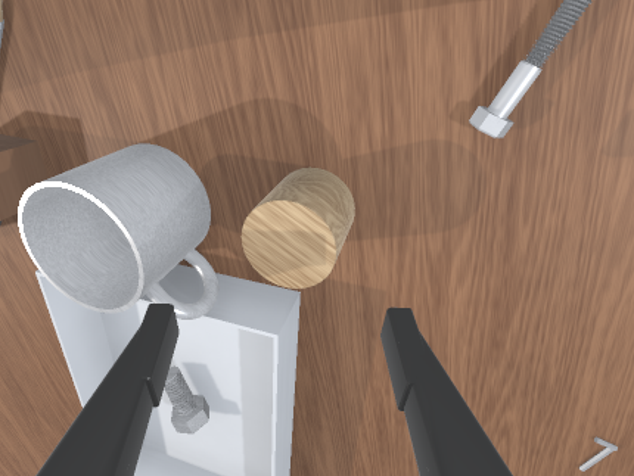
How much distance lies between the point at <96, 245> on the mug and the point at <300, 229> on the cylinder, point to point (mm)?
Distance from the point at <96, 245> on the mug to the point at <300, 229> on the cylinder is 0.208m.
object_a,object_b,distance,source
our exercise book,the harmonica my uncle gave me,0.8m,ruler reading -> 208 millimetres
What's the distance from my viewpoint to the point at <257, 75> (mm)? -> 279 millimetres
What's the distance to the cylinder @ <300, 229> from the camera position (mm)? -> 249 millimetres
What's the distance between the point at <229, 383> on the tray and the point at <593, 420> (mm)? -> 343 millimetres
